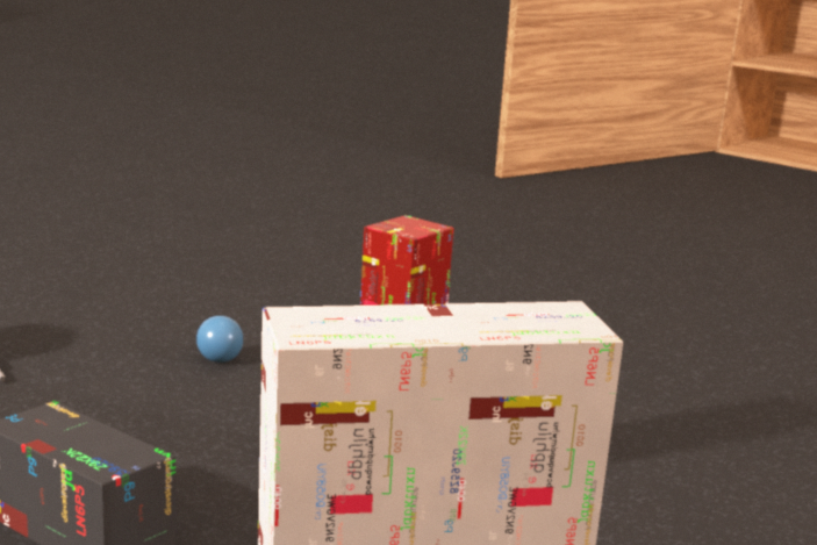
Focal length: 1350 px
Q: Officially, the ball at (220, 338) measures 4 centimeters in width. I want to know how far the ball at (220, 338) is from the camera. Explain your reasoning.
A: Real size = 4.0 cm (as stated)
Endpoints: (196, 339), (242, 339)
Size in the image = 242 - 196 = 46 px
Depth = focal length × real size / size in the image = 1350 × 4.0 / 46 = 117.4 cm
